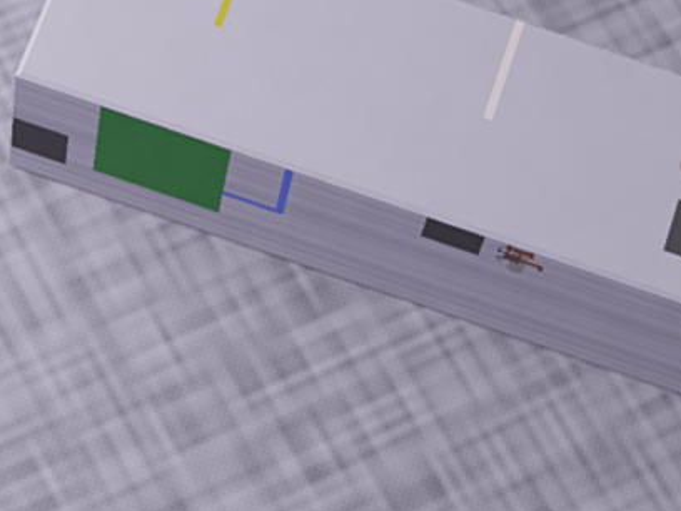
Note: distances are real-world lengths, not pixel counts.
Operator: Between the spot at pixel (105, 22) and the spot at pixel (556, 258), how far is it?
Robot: 93 millimetres
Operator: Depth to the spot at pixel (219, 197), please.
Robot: 597 millimetres
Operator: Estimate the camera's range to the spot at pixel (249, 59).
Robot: 587 millimetres
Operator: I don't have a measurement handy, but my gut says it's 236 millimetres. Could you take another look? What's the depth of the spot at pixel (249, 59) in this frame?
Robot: 587 millimetres
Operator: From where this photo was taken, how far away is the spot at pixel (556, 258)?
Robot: 578 millimetres
